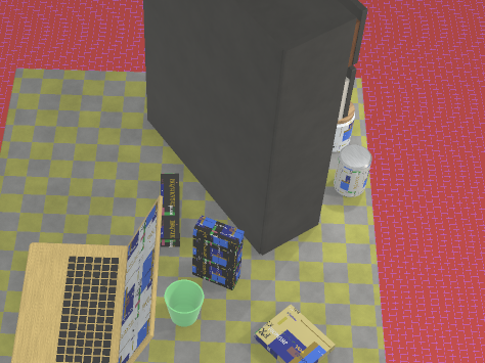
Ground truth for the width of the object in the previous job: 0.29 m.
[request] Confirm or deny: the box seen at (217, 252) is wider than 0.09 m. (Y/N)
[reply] Y
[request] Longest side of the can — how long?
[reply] approximately 0.12 m
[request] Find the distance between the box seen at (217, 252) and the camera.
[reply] approximately 2.17 m
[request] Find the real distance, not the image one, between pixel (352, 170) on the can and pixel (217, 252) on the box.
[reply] approximately 0.39 m
